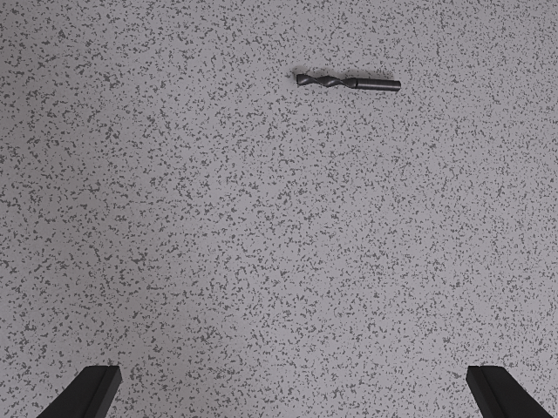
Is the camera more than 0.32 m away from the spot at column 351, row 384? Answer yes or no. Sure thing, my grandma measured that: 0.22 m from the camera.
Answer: no
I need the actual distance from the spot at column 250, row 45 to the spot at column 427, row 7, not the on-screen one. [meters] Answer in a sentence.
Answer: The straight-line distance between the spot at column 250, row 45 and the spot at column 427, row 7 is 0.11 m.
